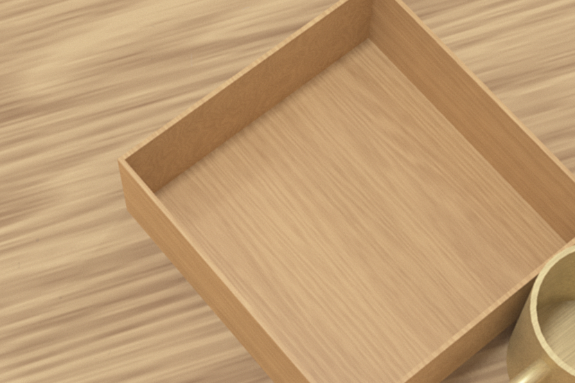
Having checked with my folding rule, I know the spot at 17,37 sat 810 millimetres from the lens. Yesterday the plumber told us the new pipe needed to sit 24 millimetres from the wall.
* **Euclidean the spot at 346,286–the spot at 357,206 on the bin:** 43 millimetres.
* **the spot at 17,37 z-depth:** 810 millimetres.
